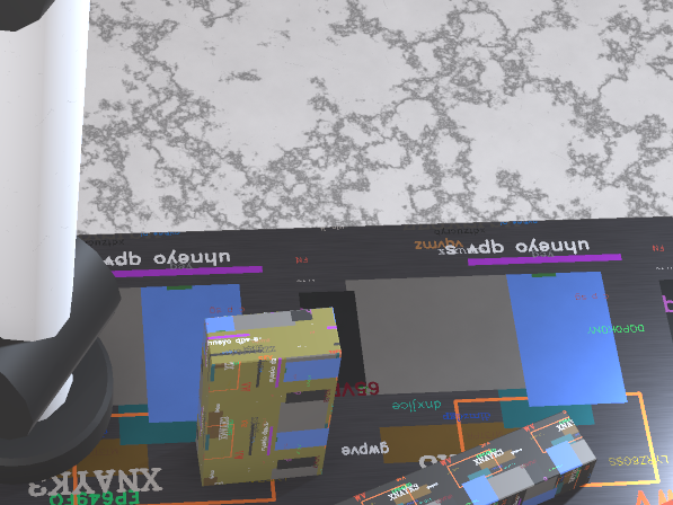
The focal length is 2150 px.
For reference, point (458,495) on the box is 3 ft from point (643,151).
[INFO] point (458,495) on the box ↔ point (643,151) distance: 3 ft.
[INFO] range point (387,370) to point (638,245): 0.6 ft.
